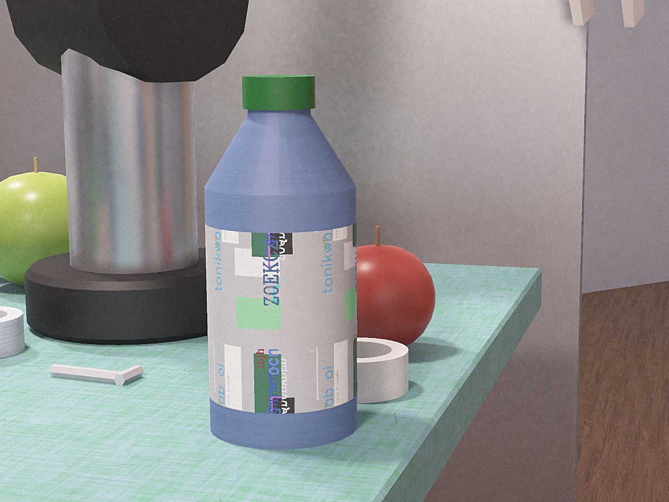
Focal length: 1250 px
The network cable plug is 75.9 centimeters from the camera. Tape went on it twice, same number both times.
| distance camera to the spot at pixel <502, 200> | 108.8 centimeters |
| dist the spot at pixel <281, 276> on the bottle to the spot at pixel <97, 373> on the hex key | 15.4 centimeters |
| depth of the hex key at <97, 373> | 60.4 centimeters |
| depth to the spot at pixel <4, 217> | 80.2 centimeters |
